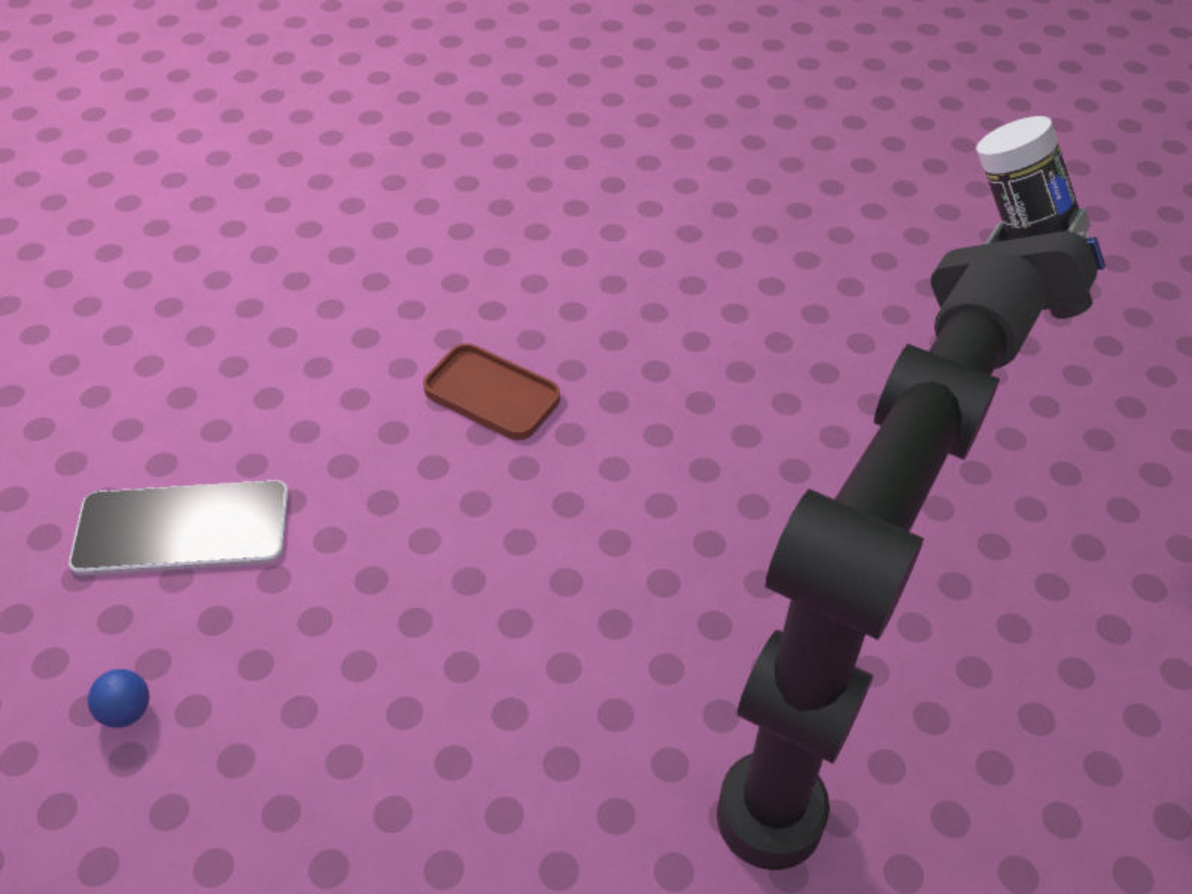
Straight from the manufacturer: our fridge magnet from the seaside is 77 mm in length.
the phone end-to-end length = 161 mm.
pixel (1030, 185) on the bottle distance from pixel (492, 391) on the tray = 459 mm.
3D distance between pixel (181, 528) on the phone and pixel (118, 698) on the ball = 164 mm.
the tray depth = 1048 mm.
